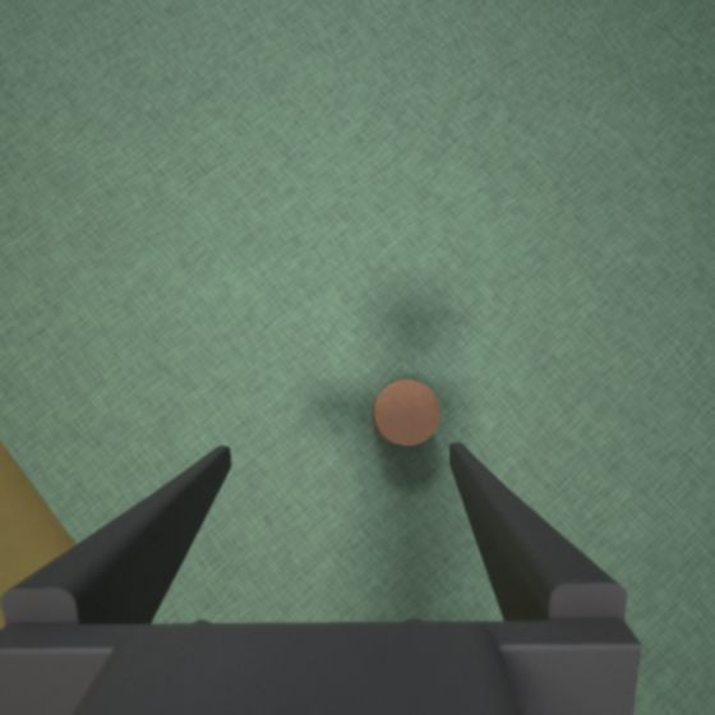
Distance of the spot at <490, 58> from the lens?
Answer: roughly 427 mm
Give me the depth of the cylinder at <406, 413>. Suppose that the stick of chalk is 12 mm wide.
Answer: roughly 318 mm
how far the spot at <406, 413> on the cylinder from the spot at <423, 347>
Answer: roughly 80 mm
